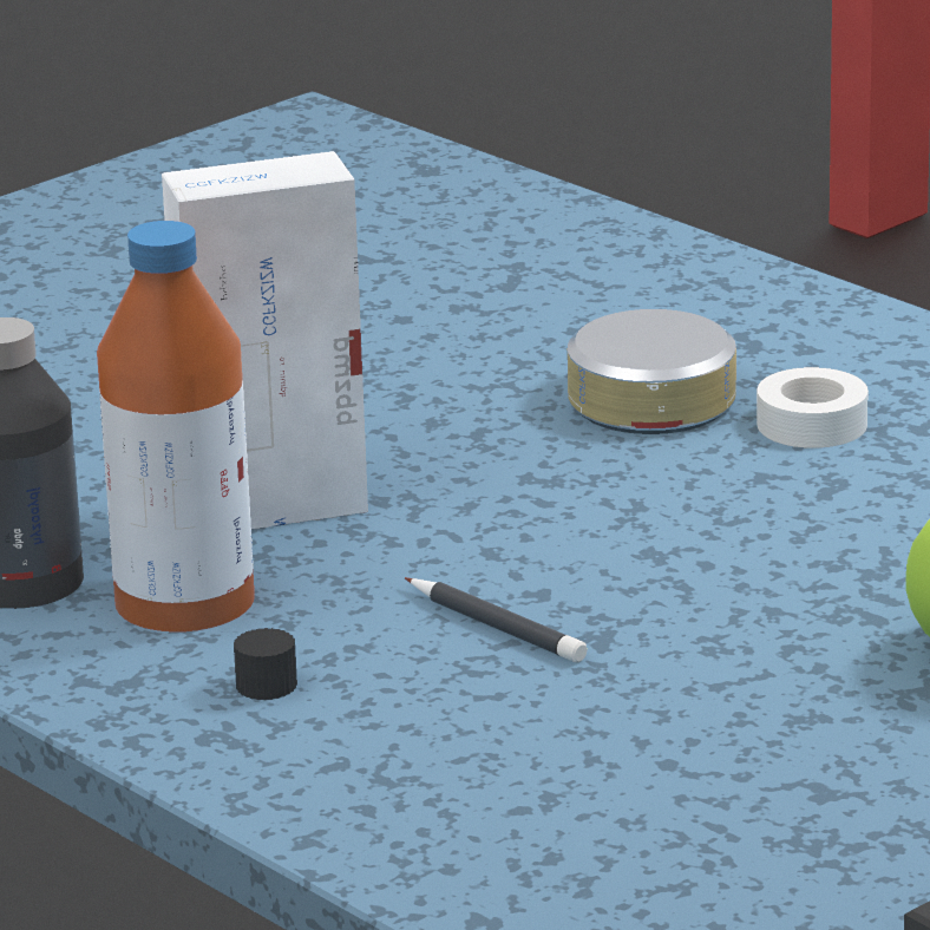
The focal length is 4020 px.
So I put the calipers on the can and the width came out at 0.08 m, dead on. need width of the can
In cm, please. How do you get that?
Actual span = 8.0 cm, as given
So the width is 8.0 cm.
